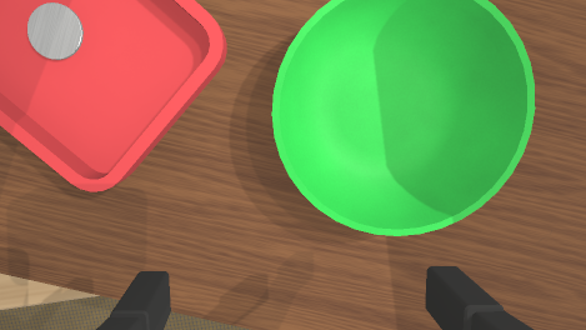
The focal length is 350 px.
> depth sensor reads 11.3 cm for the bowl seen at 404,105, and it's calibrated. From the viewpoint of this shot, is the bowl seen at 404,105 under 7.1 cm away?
No.
